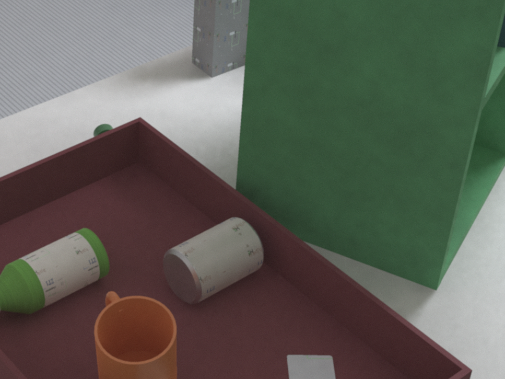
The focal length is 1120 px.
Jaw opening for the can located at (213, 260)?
7 centimetres.
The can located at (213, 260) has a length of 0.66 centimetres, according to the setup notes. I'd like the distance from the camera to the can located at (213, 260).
136 centimetres.
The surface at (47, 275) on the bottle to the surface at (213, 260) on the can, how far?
20 centimetres.
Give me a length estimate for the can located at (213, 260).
Roughly 13 centimetres. The 0.66 centimetres figure must have the wrong number or unit.
